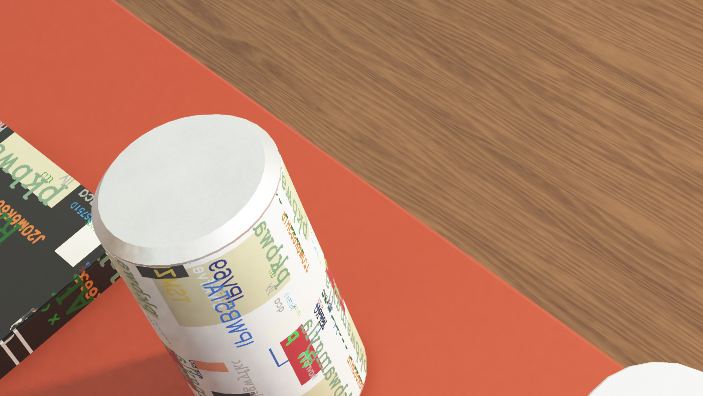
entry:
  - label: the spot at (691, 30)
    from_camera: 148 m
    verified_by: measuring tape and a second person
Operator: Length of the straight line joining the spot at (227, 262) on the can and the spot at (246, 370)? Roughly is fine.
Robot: 6 cm
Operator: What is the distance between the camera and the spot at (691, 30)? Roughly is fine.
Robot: That 148 m doesn't fit this picture. I'd estimate 148 cm.
